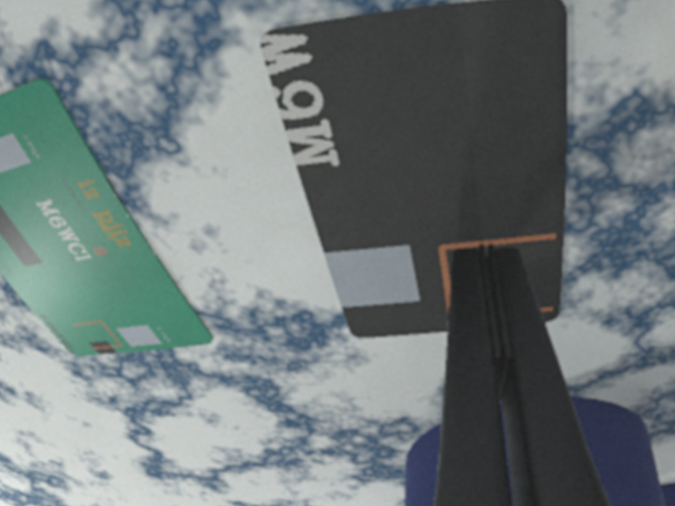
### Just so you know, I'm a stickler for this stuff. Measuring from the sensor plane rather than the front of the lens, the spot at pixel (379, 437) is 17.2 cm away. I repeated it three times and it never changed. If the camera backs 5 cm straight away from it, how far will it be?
22.2 cm

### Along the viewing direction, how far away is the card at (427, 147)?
10 cm

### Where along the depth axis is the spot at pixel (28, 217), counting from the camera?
12.2 cm

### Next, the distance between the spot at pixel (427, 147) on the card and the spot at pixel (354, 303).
4.2 cm

